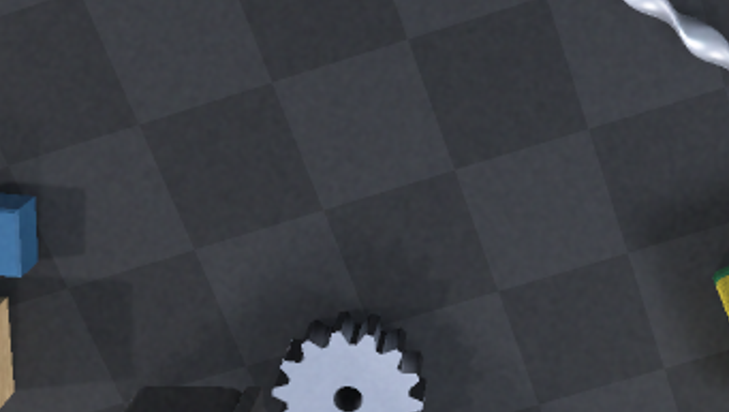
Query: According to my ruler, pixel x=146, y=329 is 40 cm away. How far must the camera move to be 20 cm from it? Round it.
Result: That comes to 20 cm.
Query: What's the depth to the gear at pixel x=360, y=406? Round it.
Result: That's 38 cm.
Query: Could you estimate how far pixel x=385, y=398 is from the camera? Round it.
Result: Depth: 38 cm.
